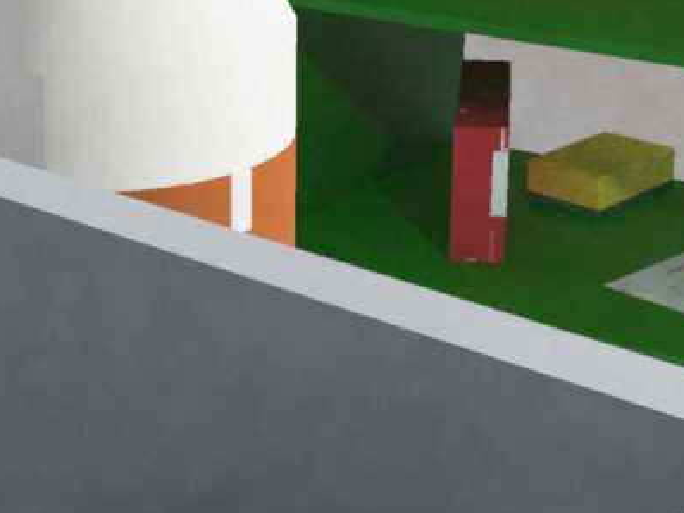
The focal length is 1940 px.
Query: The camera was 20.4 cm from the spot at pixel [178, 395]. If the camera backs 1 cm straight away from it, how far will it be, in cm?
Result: 21.4 cm
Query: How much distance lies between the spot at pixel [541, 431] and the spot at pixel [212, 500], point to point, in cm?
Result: approximately 4.5 cm
